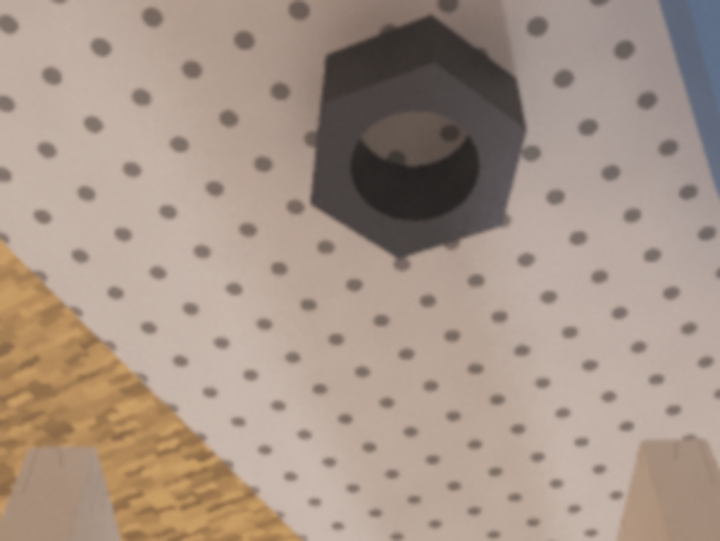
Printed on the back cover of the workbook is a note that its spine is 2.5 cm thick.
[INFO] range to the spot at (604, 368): 25 cm
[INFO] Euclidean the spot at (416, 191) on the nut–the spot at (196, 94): 4.9 cm
